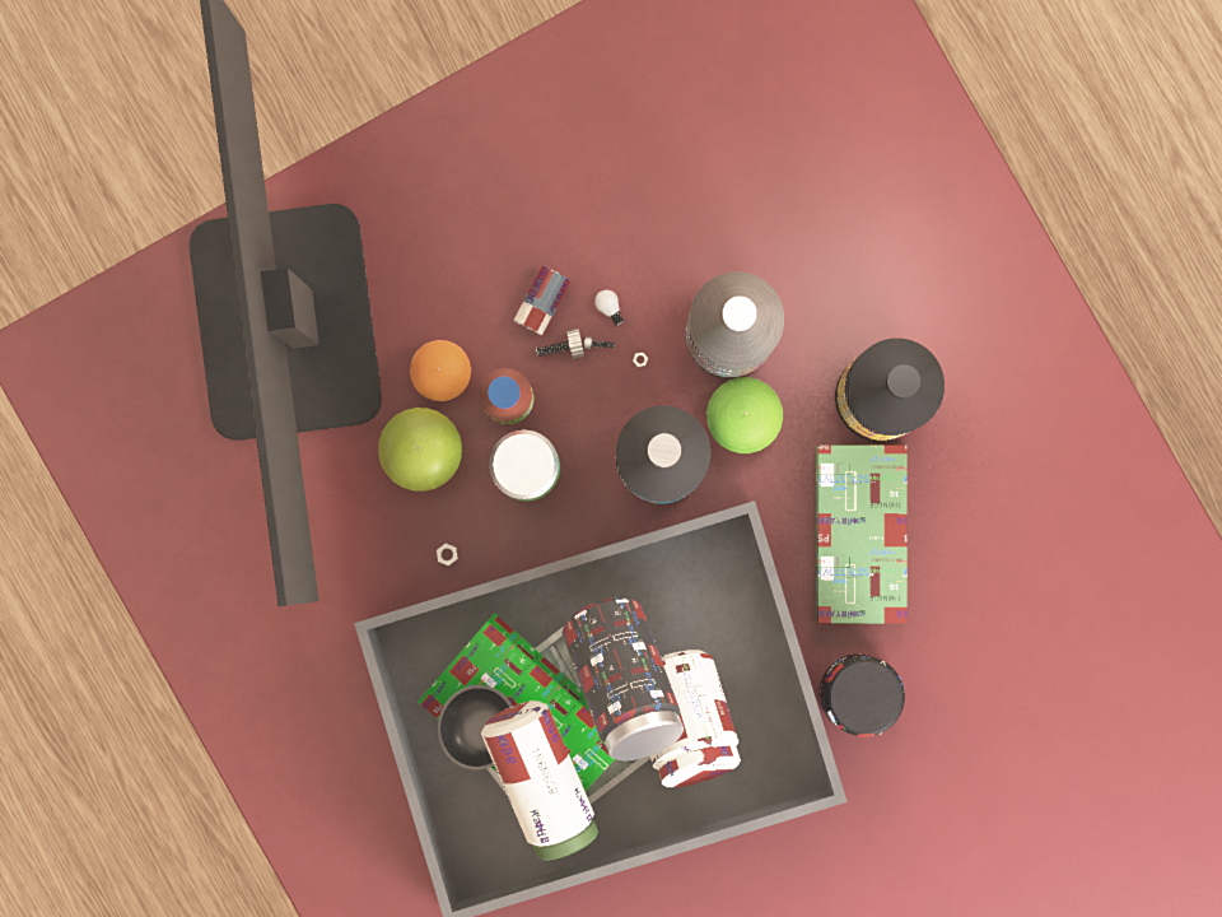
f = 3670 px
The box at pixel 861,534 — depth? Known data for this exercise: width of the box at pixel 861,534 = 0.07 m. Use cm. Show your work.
Actual size = 7.0 cm, as given
Edges: (816, 534), (905, 534)
Size in the image = 905 - 816 = 89 px
Distance from the camera = focal length * actual size / size in the image = 3670 * 7.0 / 89 = 288.7 cm
